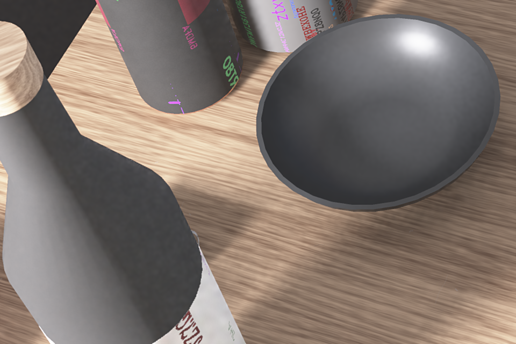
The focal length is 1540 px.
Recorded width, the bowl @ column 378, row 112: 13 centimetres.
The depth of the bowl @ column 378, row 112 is 84 centimetres.
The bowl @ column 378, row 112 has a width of 13 centimetres.
